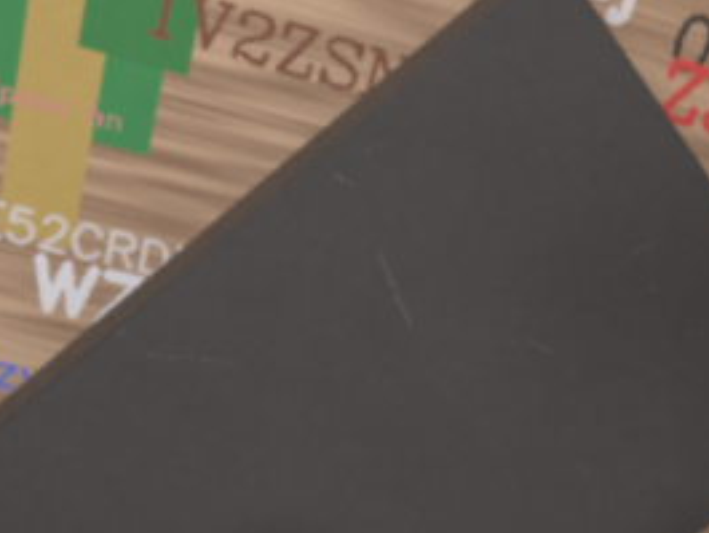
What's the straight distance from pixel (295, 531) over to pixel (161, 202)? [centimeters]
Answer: 6.9
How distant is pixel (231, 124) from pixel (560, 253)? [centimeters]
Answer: 6.8
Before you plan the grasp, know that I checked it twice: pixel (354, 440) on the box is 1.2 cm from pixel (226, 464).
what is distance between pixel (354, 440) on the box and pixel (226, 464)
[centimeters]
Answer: 1.2
